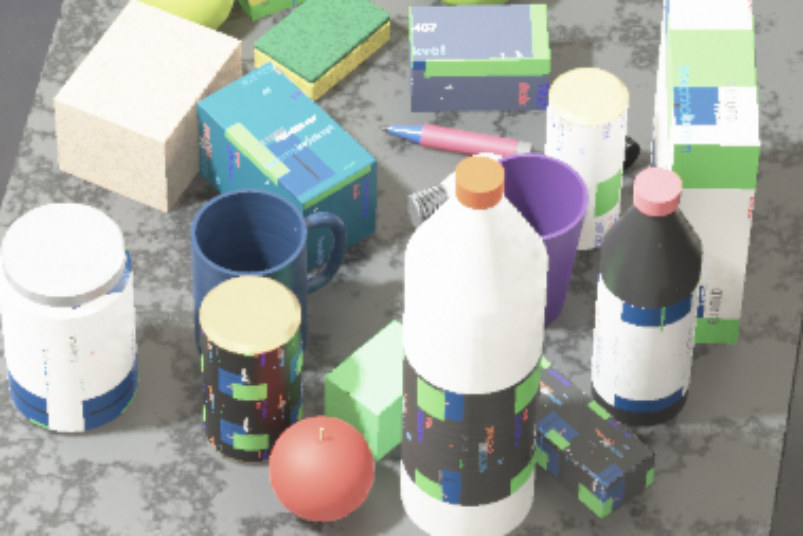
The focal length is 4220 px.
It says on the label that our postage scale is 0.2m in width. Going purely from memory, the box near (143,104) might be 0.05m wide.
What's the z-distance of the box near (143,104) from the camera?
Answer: The box near (143,104) has a depth from the camera of 2.92m.
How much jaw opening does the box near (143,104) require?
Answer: In reality, the box near (143,104) is 0.09m wide.
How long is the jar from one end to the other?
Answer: The longest visible dimension of the jar is 0.16m.
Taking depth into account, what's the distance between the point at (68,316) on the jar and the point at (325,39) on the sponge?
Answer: In the real scene, the point at (68,316) on the jar and the point at (325,39) on the sponge are separated by 0.39m, point to point.
